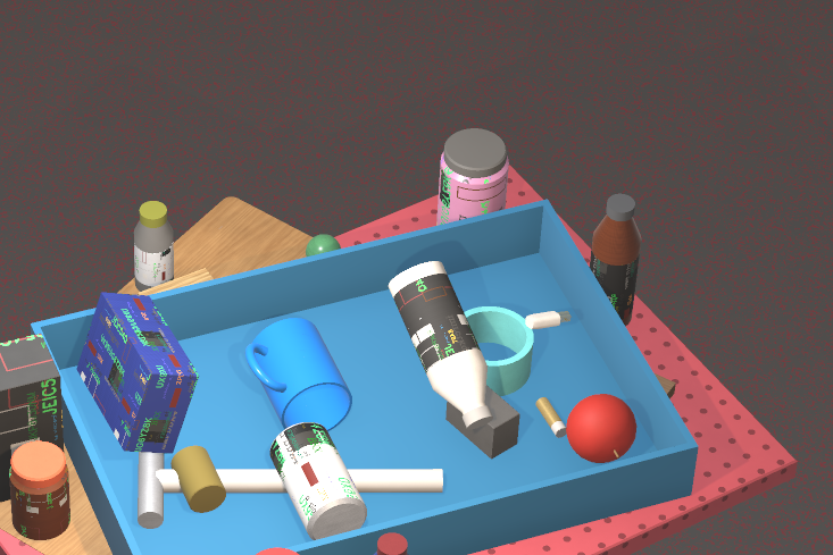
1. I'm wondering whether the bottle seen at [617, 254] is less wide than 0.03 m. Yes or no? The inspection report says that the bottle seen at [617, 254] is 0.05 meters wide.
no
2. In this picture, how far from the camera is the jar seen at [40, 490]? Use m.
3.51 m
